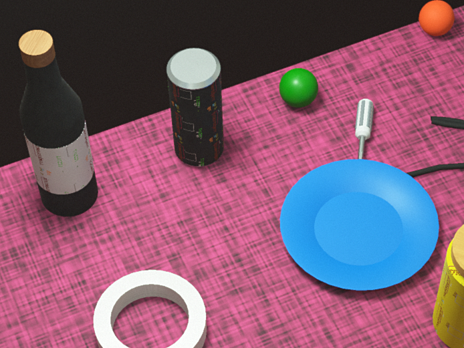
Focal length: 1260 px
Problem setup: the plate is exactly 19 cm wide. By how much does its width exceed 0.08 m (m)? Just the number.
0.11
